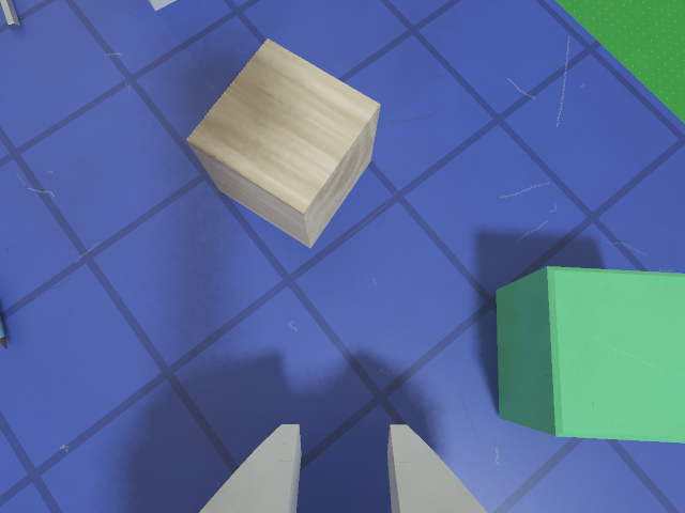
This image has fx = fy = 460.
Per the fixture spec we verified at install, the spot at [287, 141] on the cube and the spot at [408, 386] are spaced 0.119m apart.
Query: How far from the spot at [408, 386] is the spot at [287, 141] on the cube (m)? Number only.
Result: 0.119
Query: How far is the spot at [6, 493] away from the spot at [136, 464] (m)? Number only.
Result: 0.055
